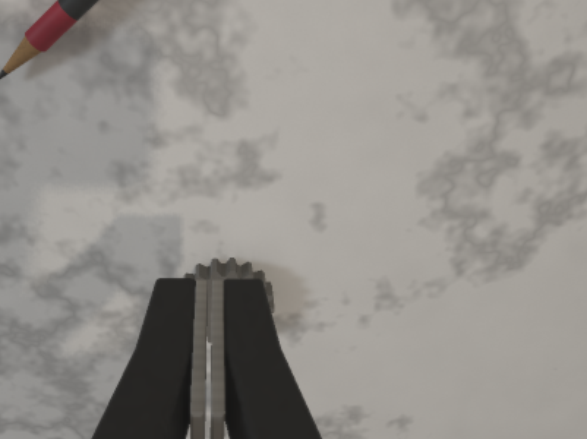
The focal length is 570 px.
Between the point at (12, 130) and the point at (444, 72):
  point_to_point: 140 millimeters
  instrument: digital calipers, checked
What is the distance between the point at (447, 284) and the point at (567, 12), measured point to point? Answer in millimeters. It comes to 106 millimeters.
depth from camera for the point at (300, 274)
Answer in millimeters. It's 224 millimeters away.
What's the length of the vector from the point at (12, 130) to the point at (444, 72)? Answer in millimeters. It comes to 140 millimeters.
